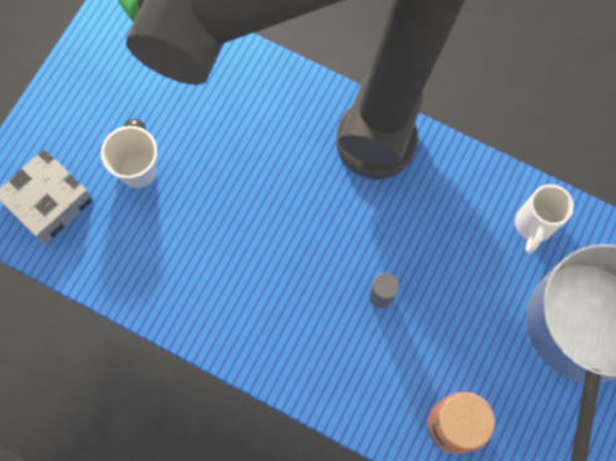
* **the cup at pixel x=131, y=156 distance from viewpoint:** 1.49 metres
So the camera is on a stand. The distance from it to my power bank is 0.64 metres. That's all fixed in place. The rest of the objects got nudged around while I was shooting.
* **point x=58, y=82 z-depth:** 1.53 metres
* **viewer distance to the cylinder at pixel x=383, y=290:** 1.36 metres
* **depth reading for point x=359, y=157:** 1.45 metres
